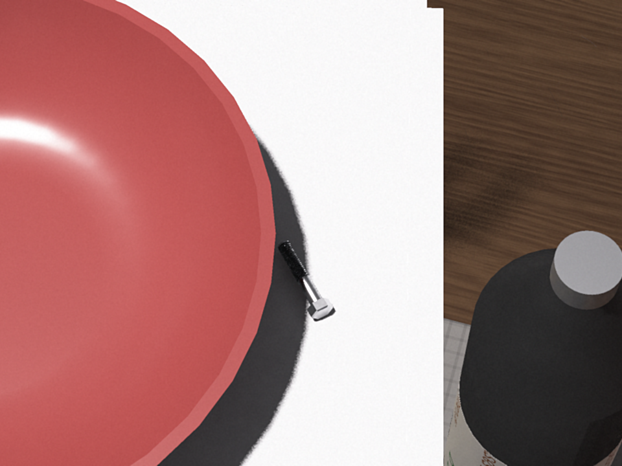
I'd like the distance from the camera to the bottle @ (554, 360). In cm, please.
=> It's roughly 80 centimeters from the lens.
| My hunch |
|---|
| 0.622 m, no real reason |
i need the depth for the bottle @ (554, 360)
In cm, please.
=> Depth: 80 centimeters.
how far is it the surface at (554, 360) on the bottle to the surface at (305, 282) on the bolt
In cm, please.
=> Approximately 42.3 centimeters.
